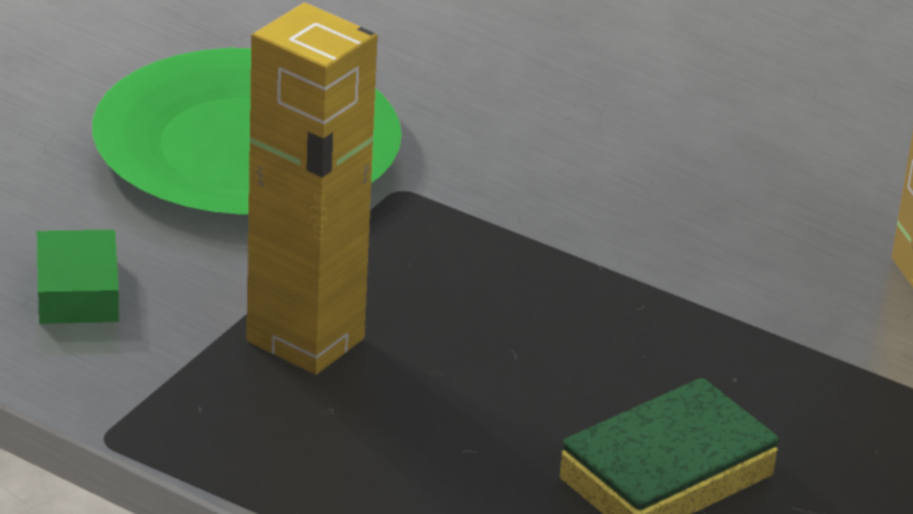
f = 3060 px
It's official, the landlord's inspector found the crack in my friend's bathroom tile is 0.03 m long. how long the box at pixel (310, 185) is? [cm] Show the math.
Depth ~ 148.6 cm
Opposite edges: (306, 370), (315, 7)
Size in the image = sqrt((315 - 306)**2 + (370 - 7)**2) = 363 px
Physical size = depth * size in the image / focal length = 148.6 * 363 / 3060 = 17.6 cm
